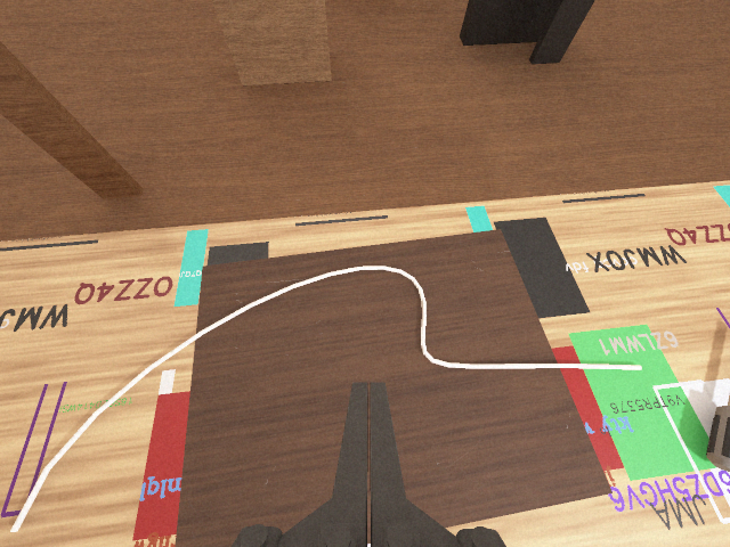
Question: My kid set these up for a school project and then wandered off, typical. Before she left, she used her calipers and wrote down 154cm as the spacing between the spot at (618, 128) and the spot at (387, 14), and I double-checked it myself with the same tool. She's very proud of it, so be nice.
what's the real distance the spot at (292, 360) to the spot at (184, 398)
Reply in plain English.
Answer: It comes to 6.7cm.

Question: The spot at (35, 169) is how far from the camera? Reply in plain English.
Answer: Depth: 127cm.

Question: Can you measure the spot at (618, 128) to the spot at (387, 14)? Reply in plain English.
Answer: I'll go with the given 154cm.

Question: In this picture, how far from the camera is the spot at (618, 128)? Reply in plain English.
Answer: The depth is 144.3cm.

